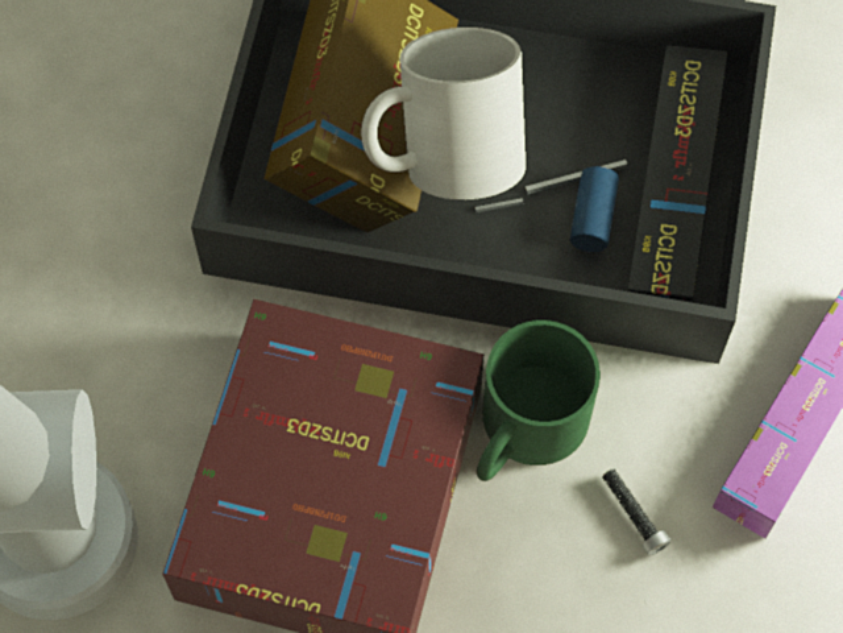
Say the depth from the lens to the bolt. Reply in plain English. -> In camera coordinates, the bolt has a depth of 1209 mm.
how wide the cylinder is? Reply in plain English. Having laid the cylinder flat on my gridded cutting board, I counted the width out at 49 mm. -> Width-wise, the cylinder comes in at 49 mm.
